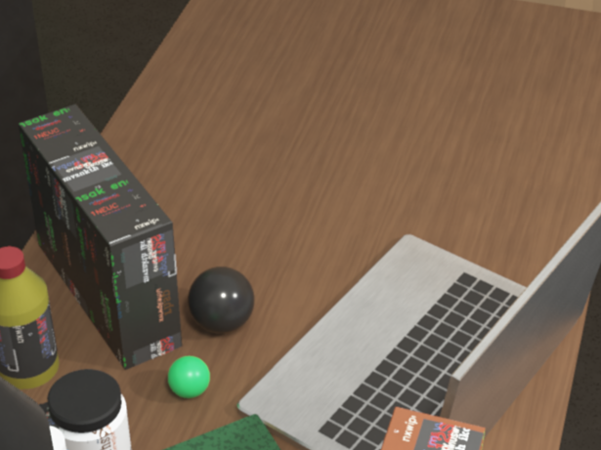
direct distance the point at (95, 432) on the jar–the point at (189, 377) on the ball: 0.165 m
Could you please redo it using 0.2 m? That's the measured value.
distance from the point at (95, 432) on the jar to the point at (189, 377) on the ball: 0.2 m
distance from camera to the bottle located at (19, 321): 1.495 m
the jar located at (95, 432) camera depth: 1.347 m
